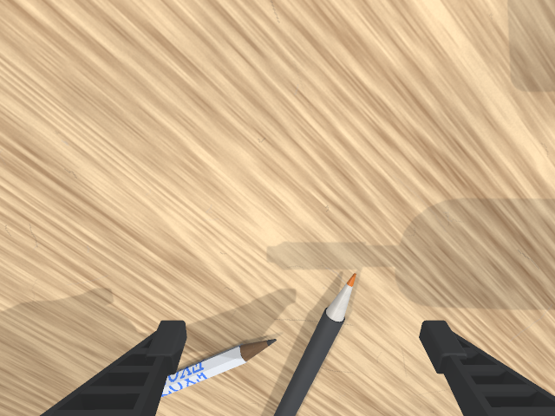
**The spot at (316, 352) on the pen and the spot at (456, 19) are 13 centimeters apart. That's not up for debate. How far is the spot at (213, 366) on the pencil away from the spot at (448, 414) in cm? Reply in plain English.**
Straight line: 12.3 centimeters.

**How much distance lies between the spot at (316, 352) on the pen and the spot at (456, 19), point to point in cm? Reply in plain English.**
Based on your figure, 13 centimeters.

